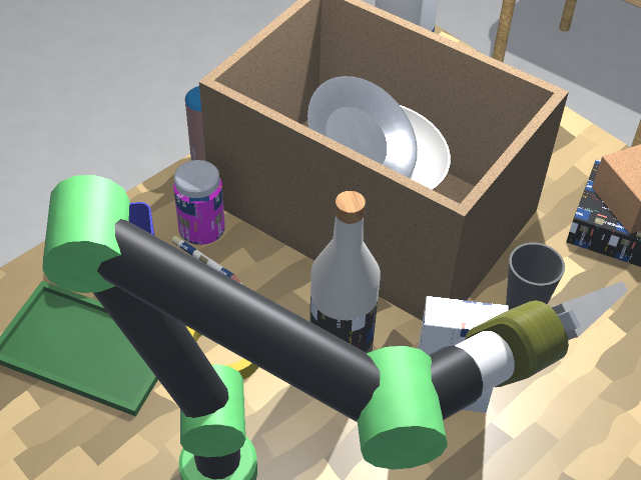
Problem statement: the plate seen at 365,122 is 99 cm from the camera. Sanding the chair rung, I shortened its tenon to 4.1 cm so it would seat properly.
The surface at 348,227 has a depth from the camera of 75.3 cm.
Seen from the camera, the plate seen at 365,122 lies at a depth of 99 cm.
